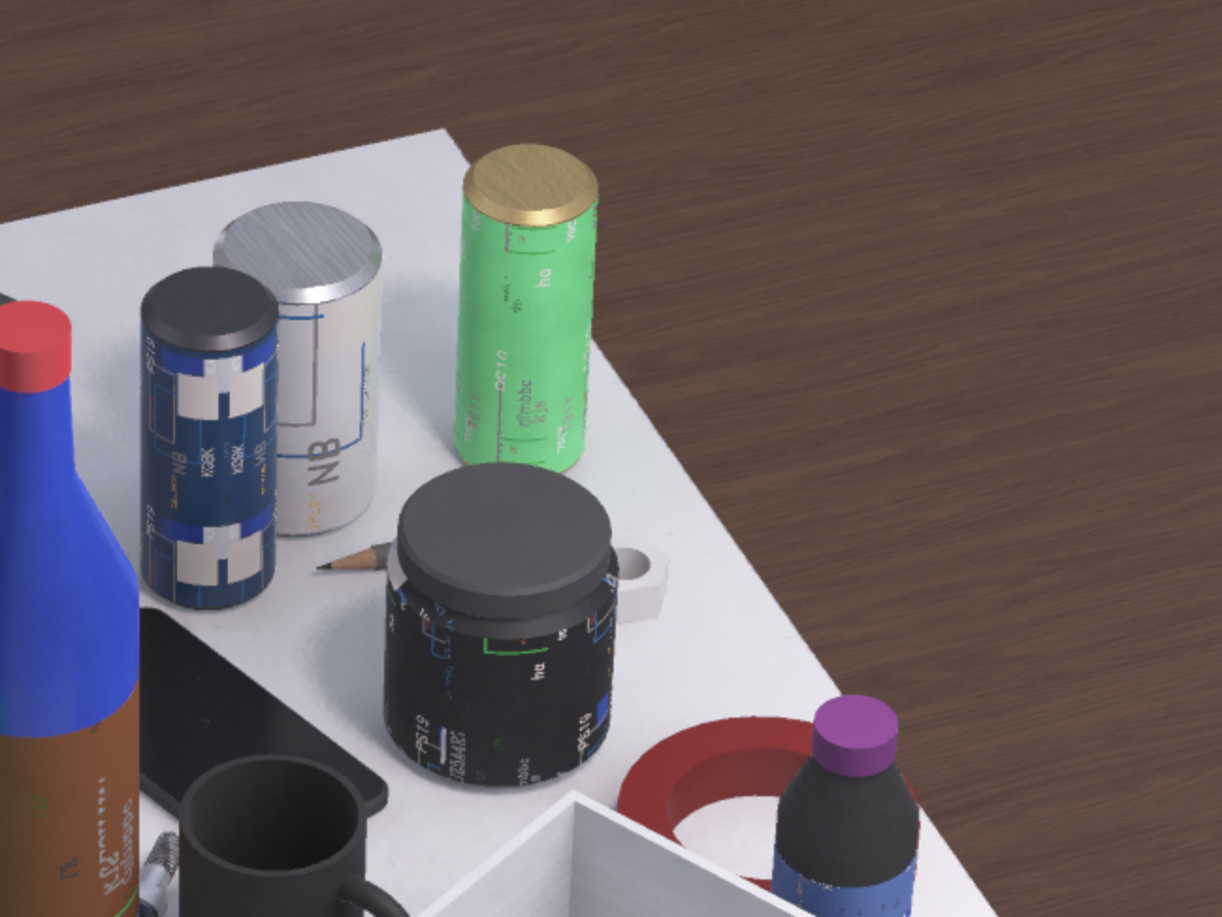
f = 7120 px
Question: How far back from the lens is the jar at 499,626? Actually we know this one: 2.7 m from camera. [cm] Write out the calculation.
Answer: Distance from the camera = 270.0 cm (as stated)
There's nothing to calculate: the depth is 270.0 cm.
